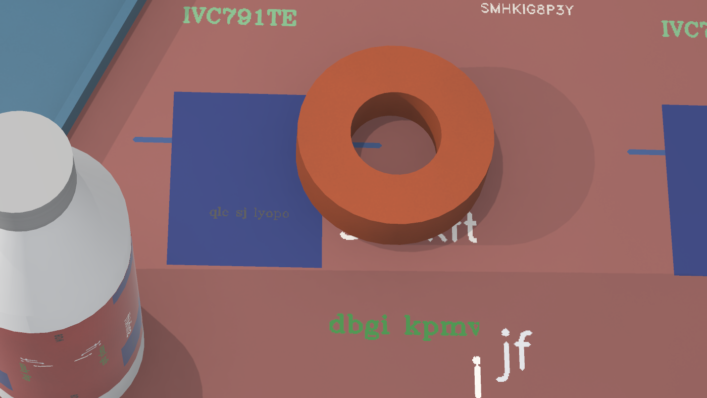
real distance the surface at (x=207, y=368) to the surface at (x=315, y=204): 0.07 m
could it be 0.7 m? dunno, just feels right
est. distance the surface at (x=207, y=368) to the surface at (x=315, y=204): 0.07 m
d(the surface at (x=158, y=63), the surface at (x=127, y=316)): 0.13 m
